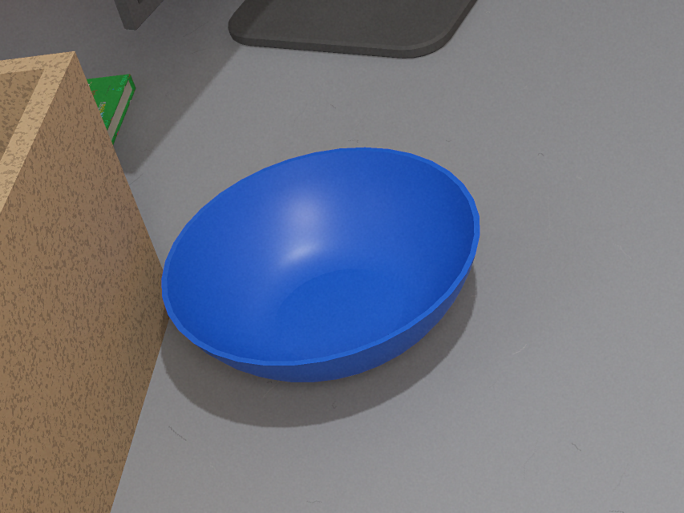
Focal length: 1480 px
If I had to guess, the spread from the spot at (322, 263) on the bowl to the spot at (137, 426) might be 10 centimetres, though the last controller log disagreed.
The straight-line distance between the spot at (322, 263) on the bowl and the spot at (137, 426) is 14 centimetres.
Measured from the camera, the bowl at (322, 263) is 83 centimetres away.
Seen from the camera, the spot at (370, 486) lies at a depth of 70 centimetres.
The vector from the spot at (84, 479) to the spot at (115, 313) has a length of 9 centimetres.
